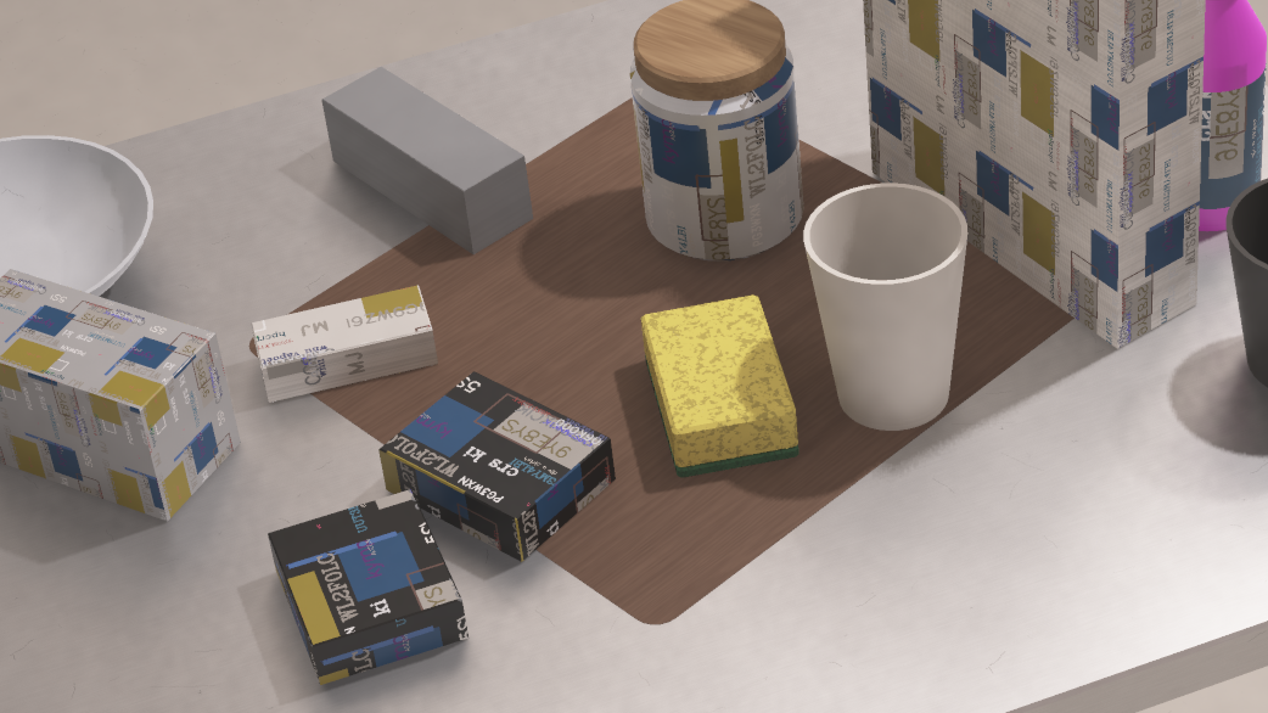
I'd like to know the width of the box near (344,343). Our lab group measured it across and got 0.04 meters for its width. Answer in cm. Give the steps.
Real size ≈ 4.0 cm (from the question)
There's nothing to calculate: the width is 4.0 cm.
